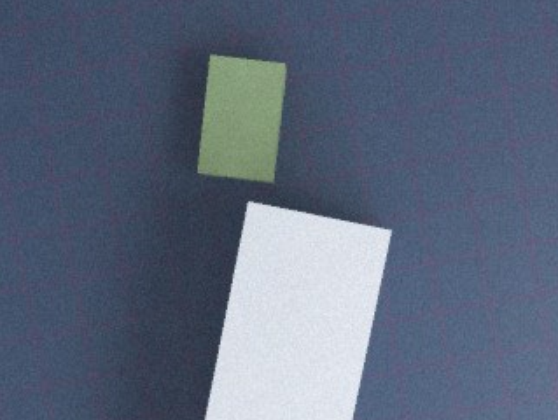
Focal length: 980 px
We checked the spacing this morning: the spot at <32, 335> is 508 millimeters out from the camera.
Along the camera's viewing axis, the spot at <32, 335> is 508 millimeters out.
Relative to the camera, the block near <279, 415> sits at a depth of 442 millimeters.
